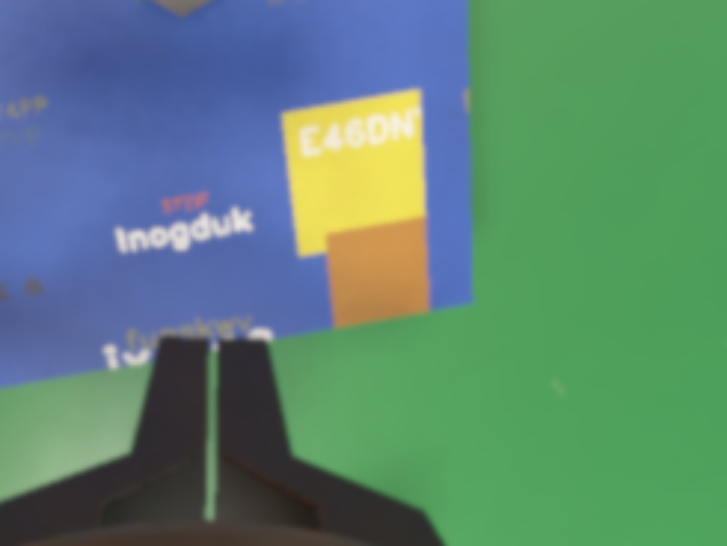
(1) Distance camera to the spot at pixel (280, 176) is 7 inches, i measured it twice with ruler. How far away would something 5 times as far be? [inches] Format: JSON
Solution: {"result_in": 35}
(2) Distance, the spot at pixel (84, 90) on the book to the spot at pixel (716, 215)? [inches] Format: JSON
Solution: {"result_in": 7}
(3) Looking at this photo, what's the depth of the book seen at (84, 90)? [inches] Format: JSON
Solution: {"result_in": 6}
